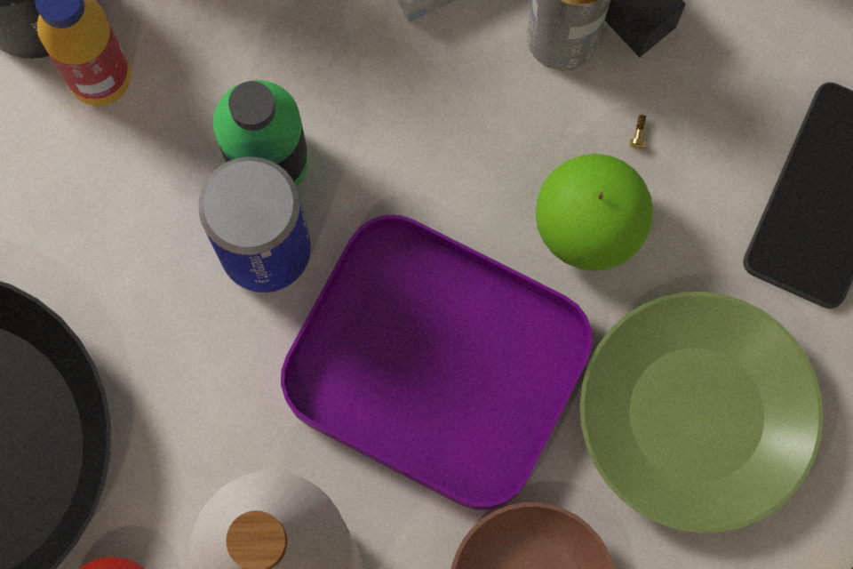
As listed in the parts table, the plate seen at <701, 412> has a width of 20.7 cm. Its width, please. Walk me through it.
Actual size: about 20.7 cm (your figure)
Answer: 20.7 cm
